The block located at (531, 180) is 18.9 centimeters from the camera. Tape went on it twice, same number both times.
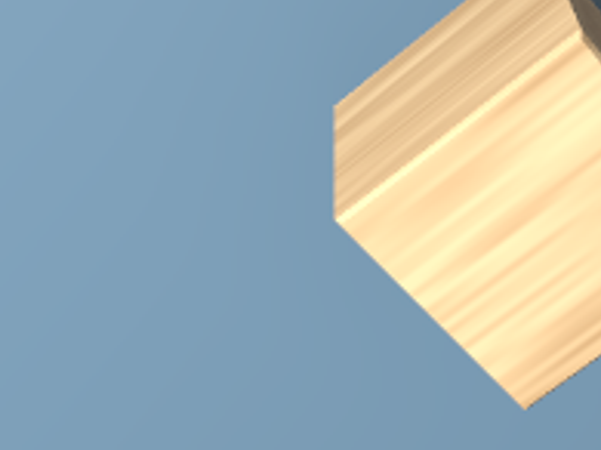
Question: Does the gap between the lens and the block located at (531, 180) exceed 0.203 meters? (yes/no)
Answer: no

